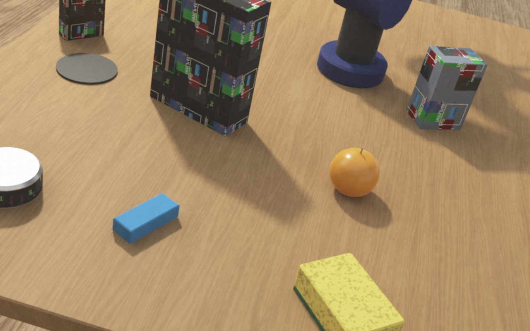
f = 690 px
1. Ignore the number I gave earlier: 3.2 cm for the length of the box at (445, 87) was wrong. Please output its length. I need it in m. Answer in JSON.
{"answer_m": 0.142}
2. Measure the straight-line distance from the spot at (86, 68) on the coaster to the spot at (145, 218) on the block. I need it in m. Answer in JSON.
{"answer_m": 0.391}
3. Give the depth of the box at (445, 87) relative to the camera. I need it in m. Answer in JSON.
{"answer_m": 1.115}
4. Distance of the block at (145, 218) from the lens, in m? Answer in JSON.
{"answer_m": 0.82}
